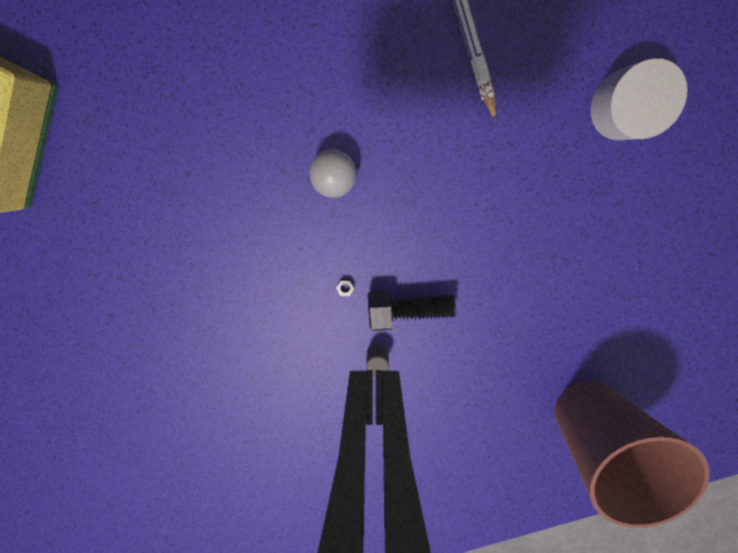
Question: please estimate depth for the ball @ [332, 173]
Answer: approx. 267 mm

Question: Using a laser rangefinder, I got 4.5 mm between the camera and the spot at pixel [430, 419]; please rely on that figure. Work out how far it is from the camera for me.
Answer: 4.5 mm can't be right. It looks like about 368 mm.

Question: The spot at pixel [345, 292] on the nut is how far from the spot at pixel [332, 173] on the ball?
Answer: approx. 104 mm

